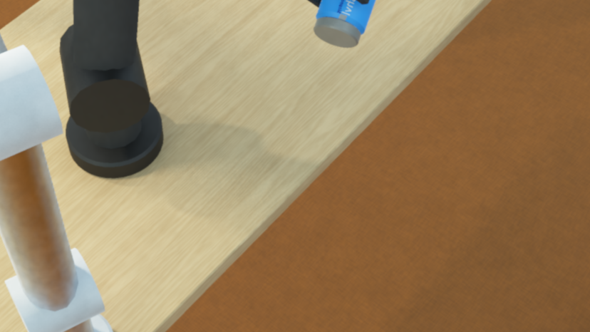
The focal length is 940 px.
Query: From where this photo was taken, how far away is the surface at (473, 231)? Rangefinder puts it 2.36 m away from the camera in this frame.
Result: 2.36 m.
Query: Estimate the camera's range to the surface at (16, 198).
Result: Approximately 0.783 m.
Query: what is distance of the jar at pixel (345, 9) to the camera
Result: Approximately 1.199 m.
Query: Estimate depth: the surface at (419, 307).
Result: Approximately 2.23 m.
